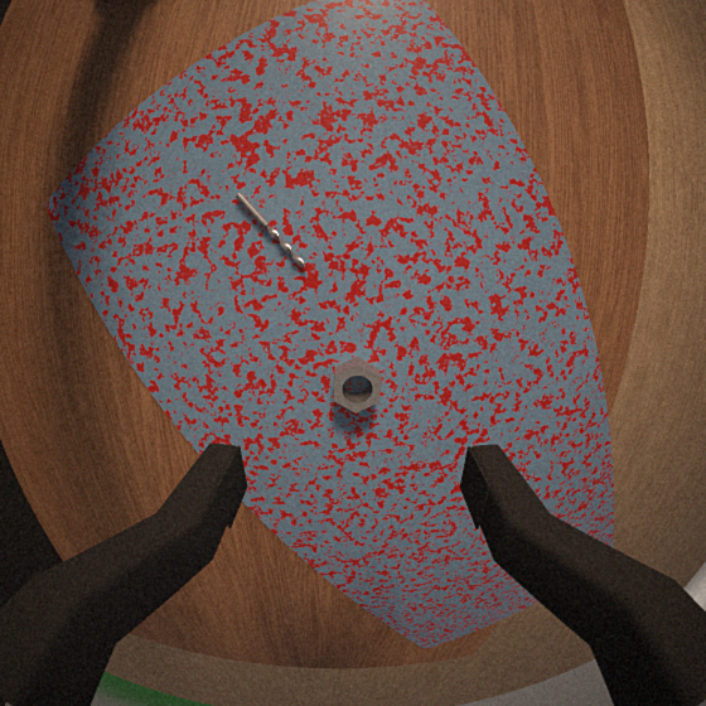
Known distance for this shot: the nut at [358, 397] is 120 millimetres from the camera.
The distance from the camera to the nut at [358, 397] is 120 millimetres.
